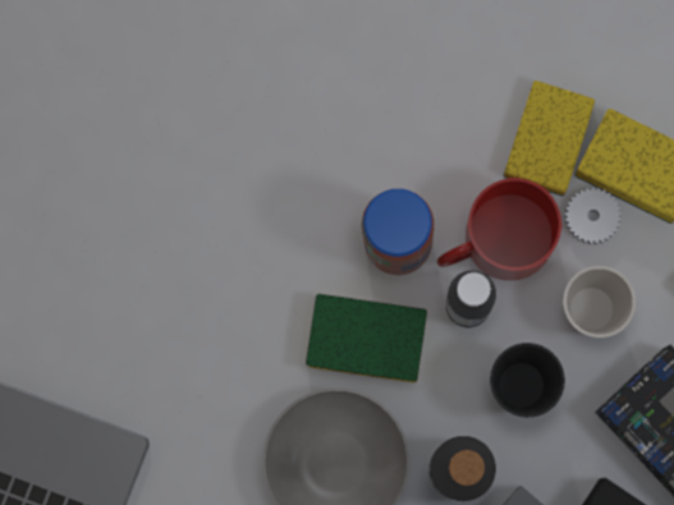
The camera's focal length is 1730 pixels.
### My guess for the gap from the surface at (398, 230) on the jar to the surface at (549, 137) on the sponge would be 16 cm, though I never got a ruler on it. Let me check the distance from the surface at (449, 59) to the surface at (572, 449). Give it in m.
0.42 m

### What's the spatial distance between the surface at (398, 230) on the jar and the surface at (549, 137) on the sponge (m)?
0.22 m

